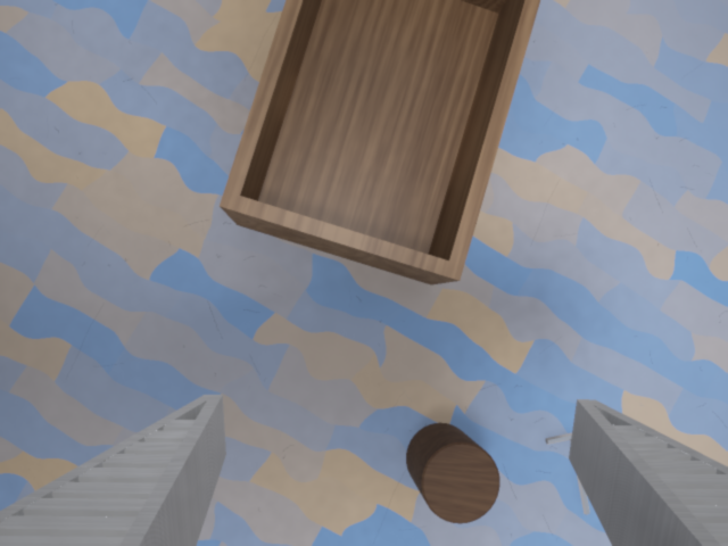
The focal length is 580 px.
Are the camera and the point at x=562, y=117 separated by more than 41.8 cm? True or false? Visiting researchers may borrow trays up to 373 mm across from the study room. false
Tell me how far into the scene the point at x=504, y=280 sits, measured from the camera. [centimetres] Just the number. 31.2
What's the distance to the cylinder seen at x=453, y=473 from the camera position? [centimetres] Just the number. 26
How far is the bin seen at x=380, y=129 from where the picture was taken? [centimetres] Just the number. 30.7
